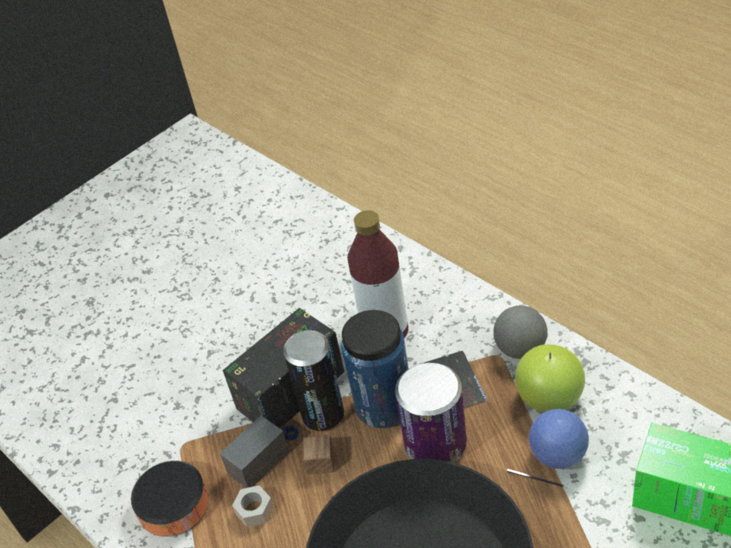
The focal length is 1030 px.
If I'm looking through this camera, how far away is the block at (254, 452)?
119.5 cm.

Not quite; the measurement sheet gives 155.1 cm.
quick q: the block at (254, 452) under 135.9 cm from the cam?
Nope.

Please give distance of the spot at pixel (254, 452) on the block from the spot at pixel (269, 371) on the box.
12.6 cm.

